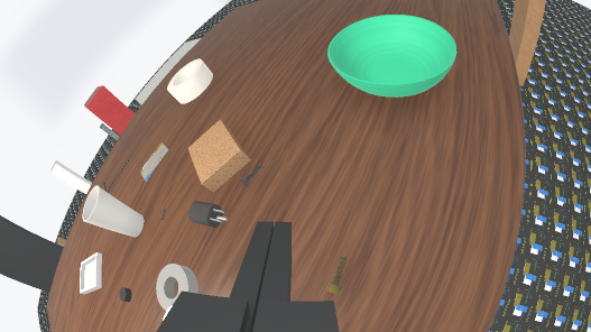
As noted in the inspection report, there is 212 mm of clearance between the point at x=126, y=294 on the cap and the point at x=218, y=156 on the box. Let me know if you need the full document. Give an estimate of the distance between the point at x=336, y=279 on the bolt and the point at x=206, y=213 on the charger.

~128 mm

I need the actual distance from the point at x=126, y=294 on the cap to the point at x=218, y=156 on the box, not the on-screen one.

212 mm

